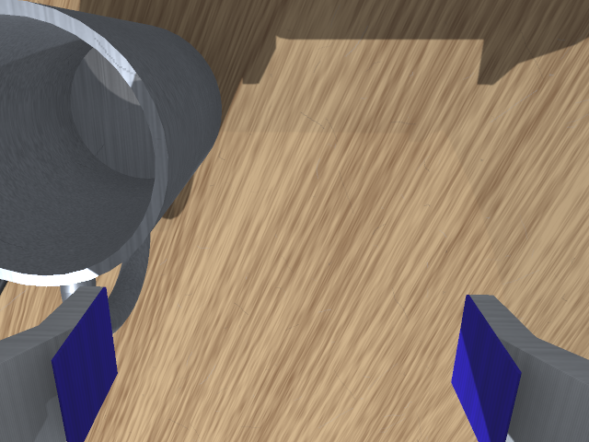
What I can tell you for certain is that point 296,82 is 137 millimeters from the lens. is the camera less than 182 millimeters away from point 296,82 yes
